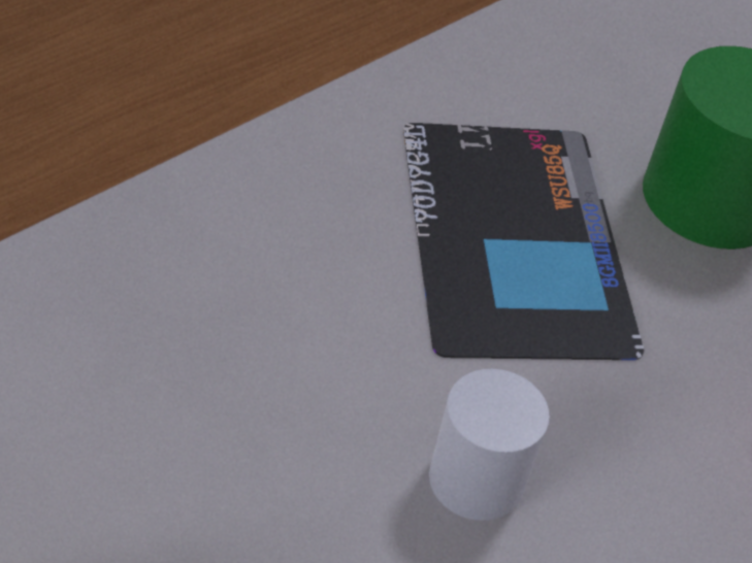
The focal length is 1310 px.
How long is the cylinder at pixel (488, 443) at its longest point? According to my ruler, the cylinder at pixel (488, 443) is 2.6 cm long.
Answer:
2.6 cm
